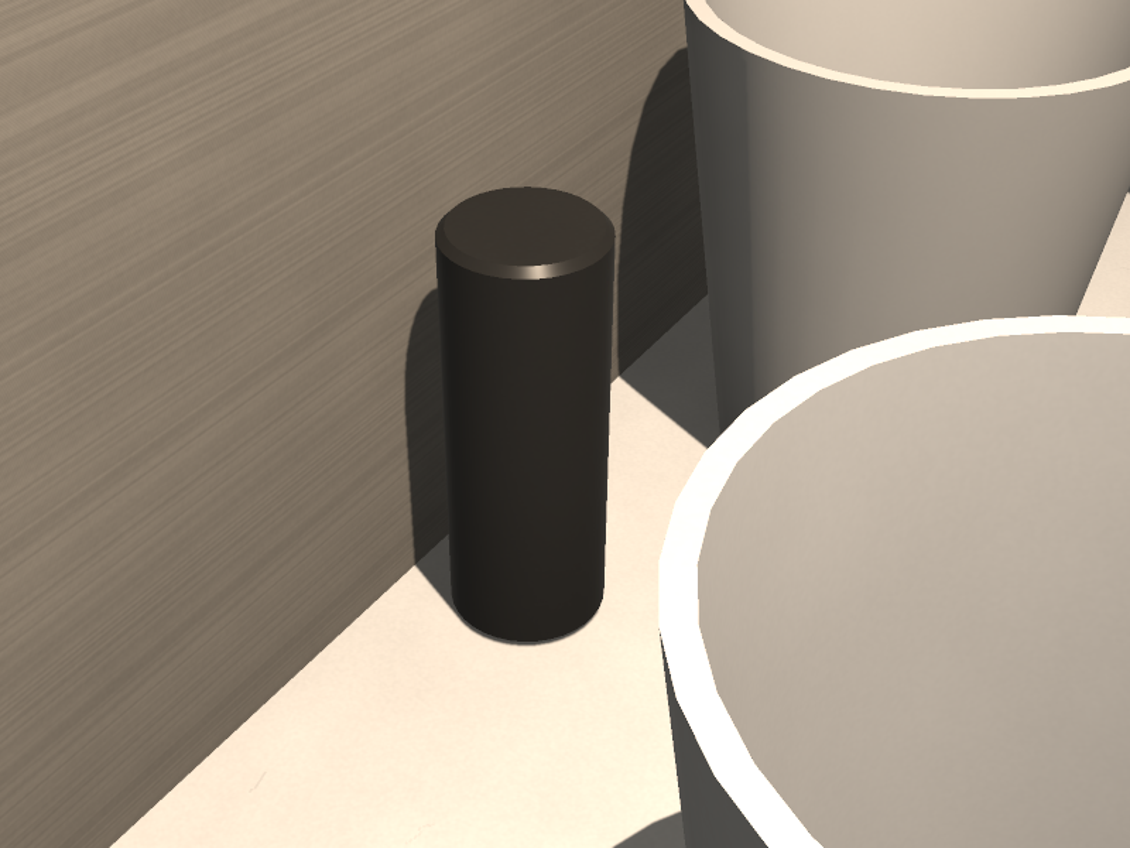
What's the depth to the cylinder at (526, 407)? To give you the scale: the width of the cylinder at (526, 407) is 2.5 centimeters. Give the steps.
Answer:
Real size = 2.5 cm (your figure)
Edge pixels: (444, 414), (609, 414)
Apparent size = 609 − 444 = 165 px
Focal length ≈ 1550 px
Distance from the camera = focal length × real size / apparent size = 1550 × 2.5 / 165 = 23.5 cm
